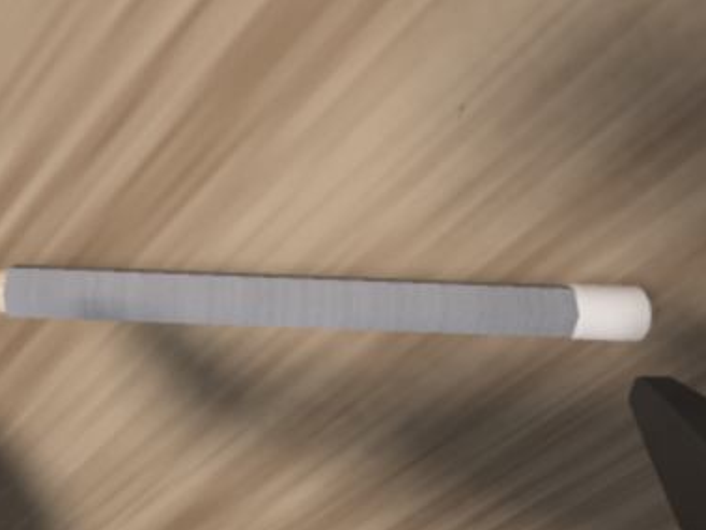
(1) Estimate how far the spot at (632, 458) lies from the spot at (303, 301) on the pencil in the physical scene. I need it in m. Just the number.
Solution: 0.094
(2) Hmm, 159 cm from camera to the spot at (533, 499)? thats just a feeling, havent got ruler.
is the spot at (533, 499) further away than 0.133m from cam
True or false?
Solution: true
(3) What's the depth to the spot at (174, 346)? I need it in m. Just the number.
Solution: 0.15
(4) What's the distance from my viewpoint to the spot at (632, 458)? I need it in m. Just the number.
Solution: 0.183
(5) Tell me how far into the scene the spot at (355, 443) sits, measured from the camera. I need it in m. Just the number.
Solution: 0.173
